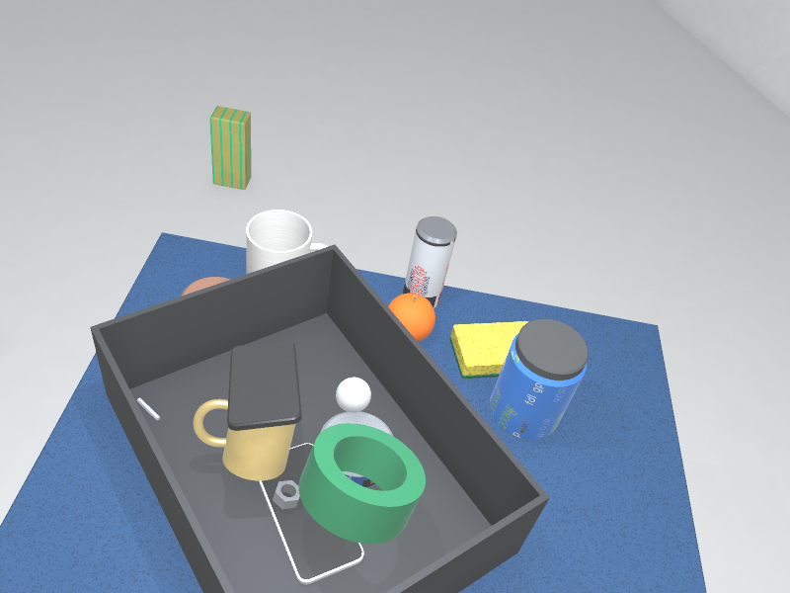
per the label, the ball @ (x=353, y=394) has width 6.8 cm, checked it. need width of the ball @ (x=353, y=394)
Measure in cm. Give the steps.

Physical span = 6.8 cm (as stated)
Answer: 6.8 cm
